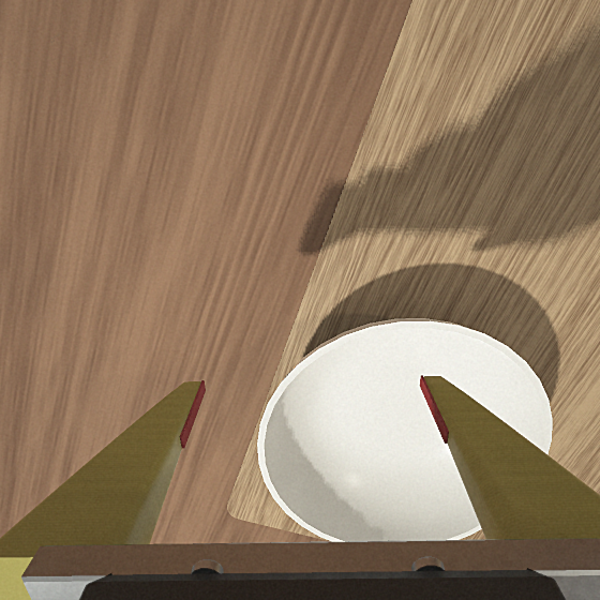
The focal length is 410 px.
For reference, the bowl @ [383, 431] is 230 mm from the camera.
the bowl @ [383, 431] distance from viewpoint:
230 mm
